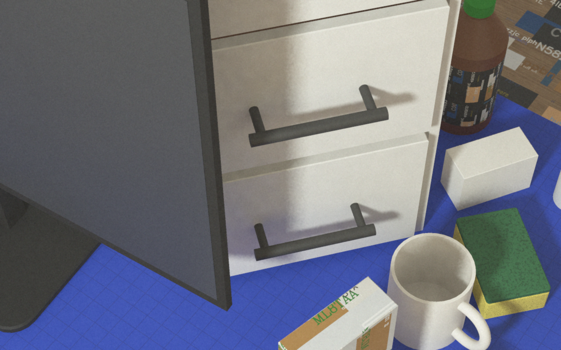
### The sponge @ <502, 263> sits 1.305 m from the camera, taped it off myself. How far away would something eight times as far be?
10.44 m.

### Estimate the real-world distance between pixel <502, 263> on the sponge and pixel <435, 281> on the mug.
Approximately 0.081 m.

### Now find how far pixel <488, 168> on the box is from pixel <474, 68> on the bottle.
Approximately 0.122 m.

